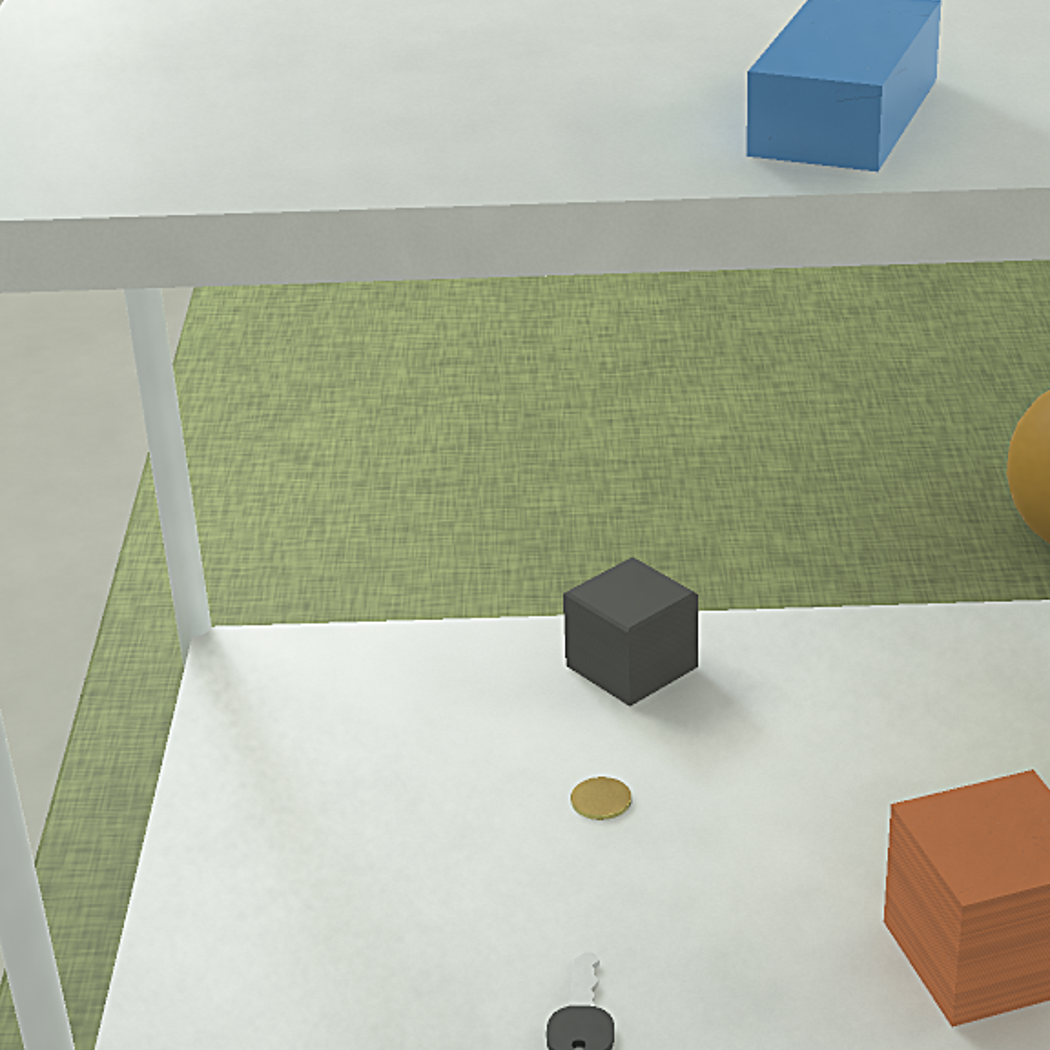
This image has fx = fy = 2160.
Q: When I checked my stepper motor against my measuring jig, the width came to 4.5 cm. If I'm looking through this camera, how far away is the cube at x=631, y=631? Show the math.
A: True size ≈ 5.5 cm
Opposite edges: (567, 666), (696, 594)
Apparent size = √((696 − 567)² + (666 − 594)²) = 148 px
Depth = focal length × true size / apparent size = 2160 × 5.5 / 148 = 80.3 cm
